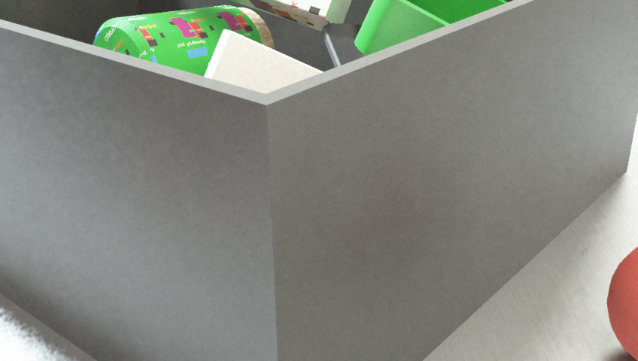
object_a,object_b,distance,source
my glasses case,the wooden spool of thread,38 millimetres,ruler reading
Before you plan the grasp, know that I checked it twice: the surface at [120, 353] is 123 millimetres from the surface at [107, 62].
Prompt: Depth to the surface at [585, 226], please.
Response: 406 millimetres

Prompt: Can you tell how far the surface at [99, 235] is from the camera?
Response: 271 millimetres

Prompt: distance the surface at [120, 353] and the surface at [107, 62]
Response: 123 millimetres

